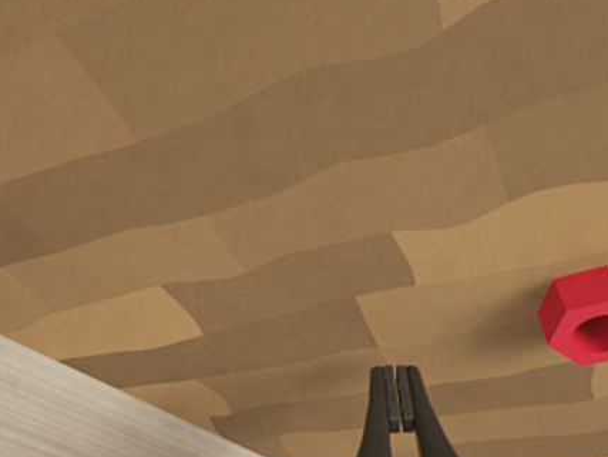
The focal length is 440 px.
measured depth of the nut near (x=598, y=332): 4 inches
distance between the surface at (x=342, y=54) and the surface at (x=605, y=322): 3 inches
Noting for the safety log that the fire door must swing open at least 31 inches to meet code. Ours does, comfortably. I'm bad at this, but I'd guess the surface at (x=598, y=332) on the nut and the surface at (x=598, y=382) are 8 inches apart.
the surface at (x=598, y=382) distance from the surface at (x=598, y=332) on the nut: 1 inch
